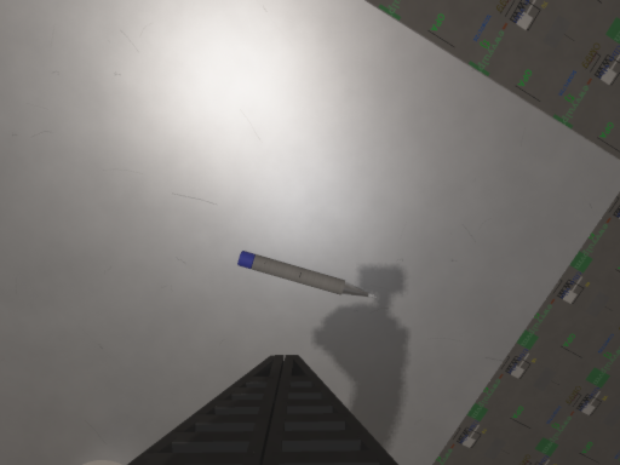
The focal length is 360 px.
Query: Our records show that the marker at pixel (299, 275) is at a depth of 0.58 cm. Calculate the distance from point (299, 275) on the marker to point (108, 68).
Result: My estimate is 26.3 cm.
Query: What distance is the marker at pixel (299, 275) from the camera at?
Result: 0.58 cm can't be right. It looks like about 35.5 cm.
